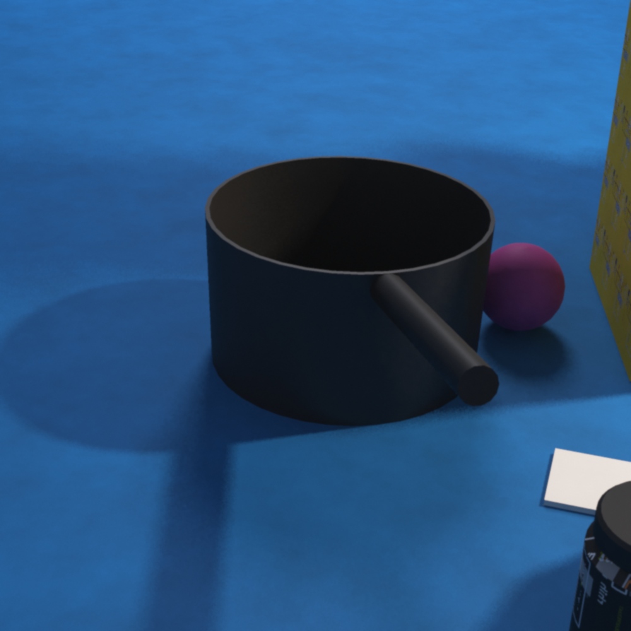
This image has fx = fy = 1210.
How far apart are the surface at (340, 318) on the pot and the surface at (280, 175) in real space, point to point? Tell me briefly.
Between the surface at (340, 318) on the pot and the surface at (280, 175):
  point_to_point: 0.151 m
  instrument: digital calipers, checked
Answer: Using the given value, 0.151 m.
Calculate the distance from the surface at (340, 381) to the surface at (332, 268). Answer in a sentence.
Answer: I get 0.155 m.
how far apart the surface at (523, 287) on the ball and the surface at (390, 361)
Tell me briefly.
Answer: 0.123 m
